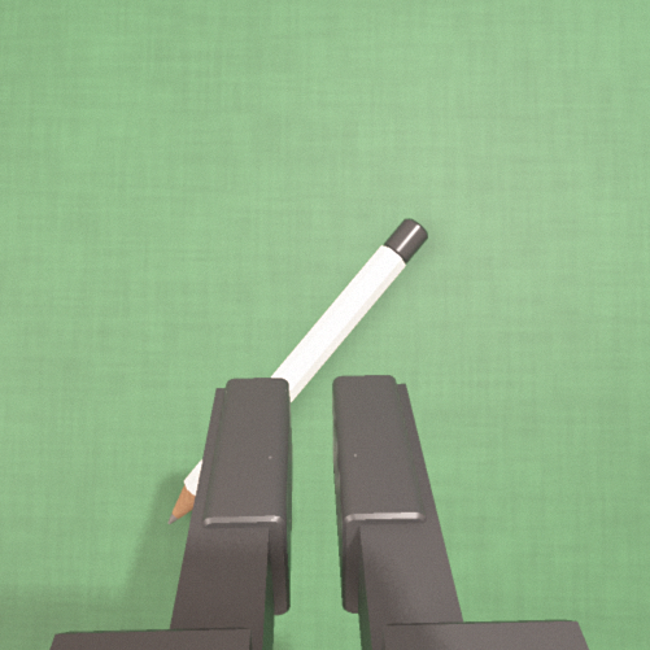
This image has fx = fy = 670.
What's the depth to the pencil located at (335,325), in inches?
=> approximately 8.2 in
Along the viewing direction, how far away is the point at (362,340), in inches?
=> approximately 8.5 in
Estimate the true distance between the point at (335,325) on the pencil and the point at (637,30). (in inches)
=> approximately 5.5 in
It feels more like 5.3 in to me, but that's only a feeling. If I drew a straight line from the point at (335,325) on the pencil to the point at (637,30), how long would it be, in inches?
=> approximately 5.5 in
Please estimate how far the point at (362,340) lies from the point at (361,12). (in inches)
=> approximately 4.3 in
